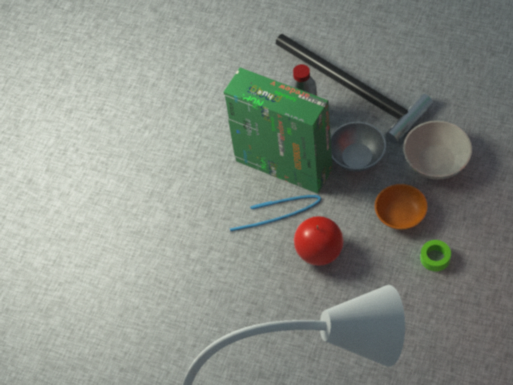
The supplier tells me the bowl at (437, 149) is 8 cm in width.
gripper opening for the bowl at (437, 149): 8 cm
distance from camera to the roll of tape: 150 cm
